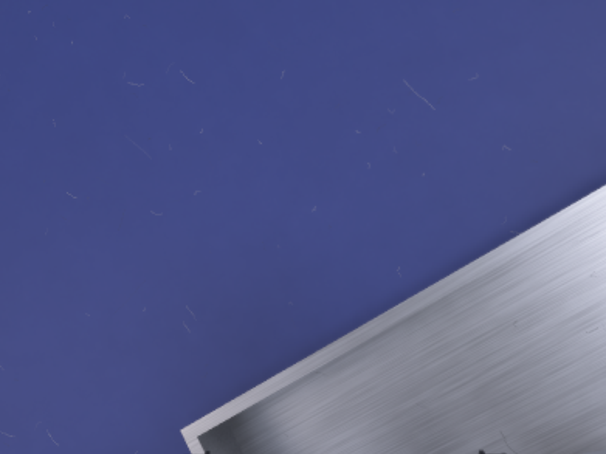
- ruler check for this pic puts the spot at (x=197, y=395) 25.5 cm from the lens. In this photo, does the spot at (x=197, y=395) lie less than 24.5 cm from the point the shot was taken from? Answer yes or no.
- No
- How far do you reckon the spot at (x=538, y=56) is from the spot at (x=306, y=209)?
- Approx. 10.3 cm
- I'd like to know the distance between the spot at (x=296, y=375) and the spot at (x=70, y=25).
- Approx. 19.4 cm
